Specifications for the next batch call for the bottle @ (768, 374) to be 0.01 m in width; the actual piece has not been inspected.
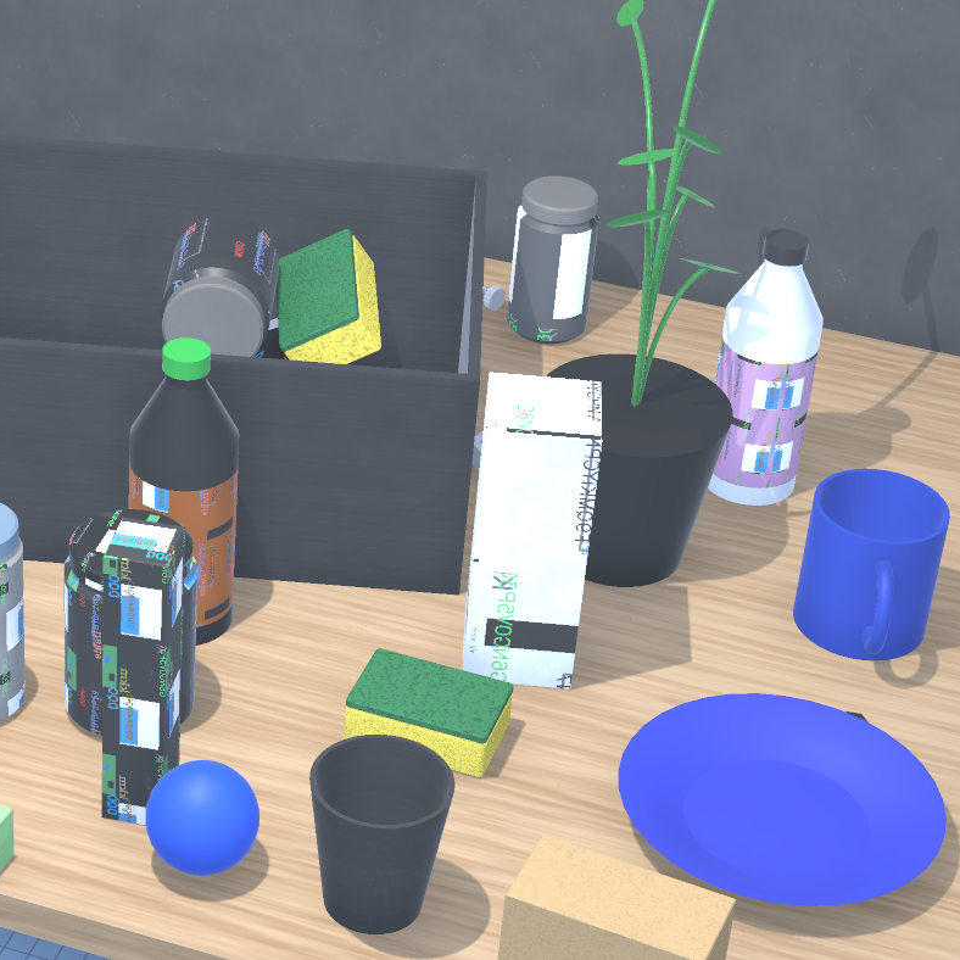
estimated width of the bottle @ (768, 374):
0.07 m.
